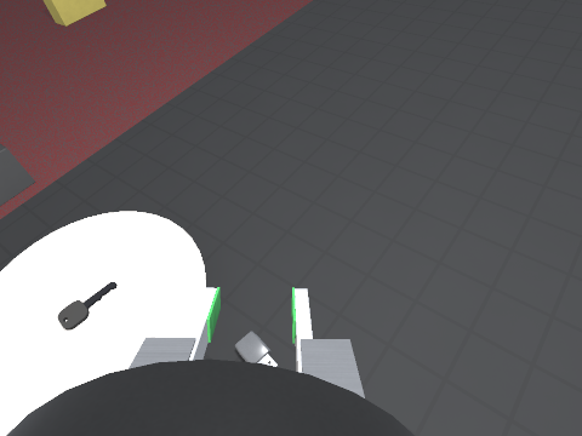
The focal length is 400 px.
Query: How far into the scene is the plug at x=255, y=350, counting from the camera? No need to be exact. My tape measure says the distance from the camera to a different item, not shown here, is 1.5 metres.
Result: ~0.29 metres
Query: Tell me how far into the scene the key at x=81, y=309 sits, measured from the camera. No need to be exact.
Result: ~0.33 metres
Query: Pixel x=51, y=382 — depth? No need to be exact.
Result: ~0.3 metres
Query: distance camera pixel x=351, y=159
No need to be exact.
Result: ~0.42 metres
